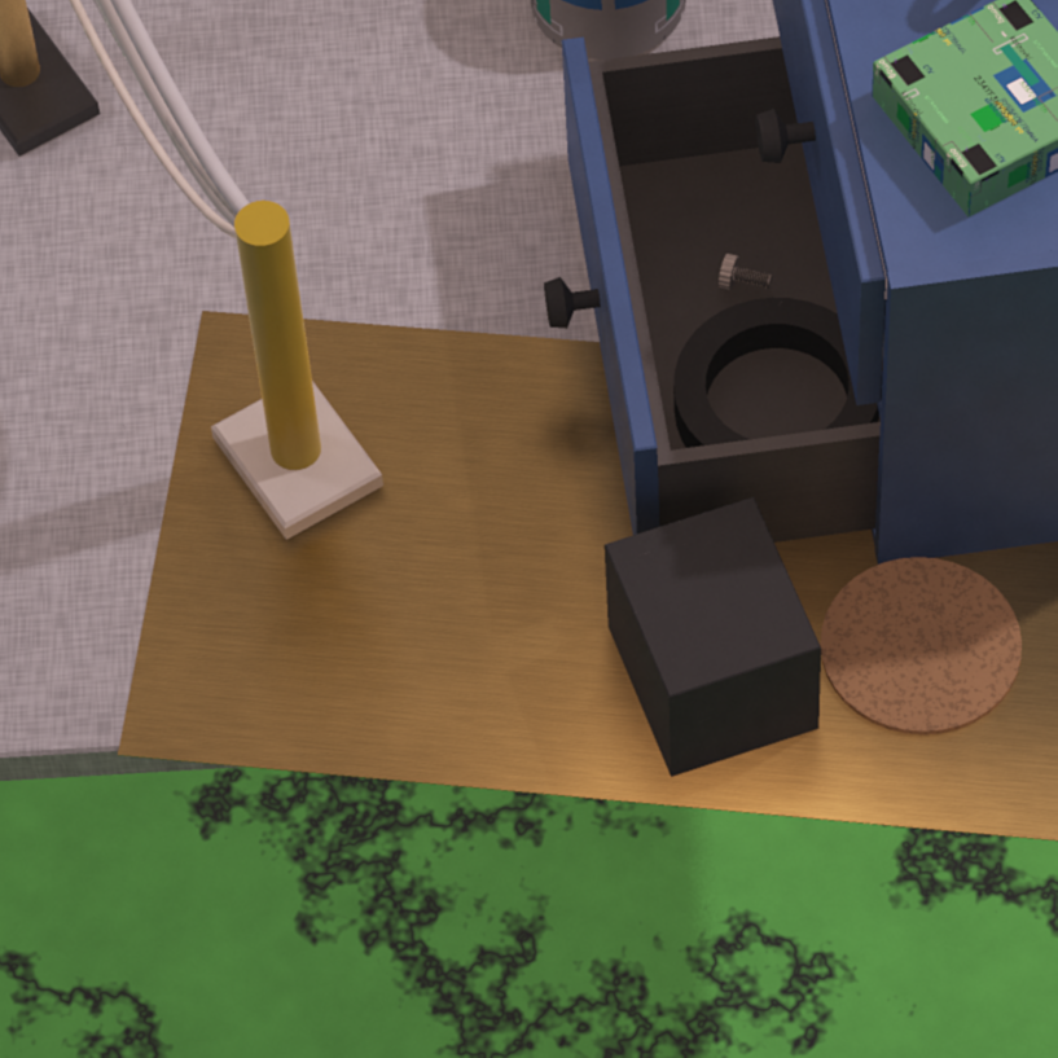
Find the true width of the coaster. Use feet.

0.3

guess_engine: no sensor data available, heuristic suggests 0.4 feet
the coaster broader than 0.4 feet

no

